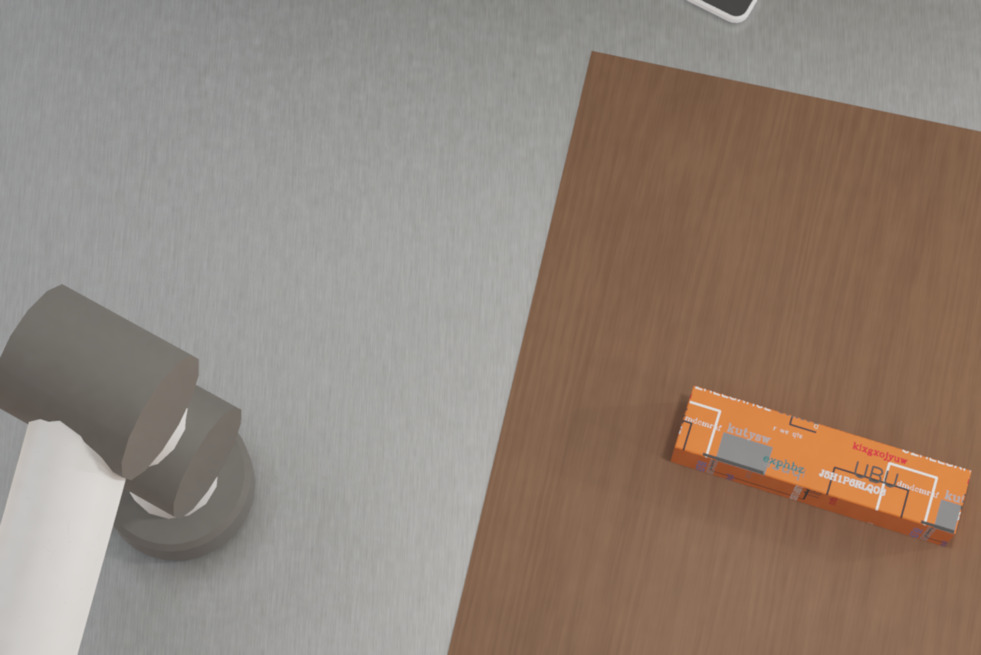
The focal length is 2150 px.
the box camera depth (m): 1.5
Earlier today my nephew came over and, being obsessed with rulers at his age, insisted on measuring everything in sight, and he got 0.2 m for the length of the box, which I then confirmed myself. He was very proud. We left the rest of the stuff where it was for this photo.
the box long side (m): 0.2
